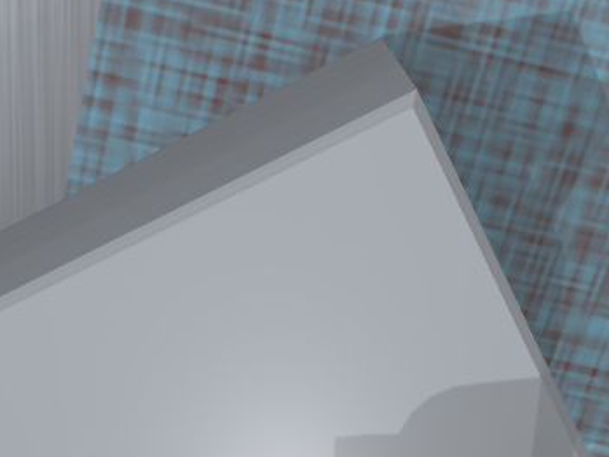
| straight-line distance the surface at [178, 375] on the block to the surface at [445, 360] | 3 centimeters |
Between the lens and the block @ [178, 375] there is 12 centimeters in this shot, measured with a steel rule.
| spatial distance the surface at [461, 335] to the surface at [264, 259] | 2.3 centimeters |
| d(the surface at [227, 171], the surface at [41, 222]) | 3.5 centimeters |
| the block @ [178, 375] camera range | 12 centimeters |
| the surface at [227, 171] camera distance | 11.8 centimeters |
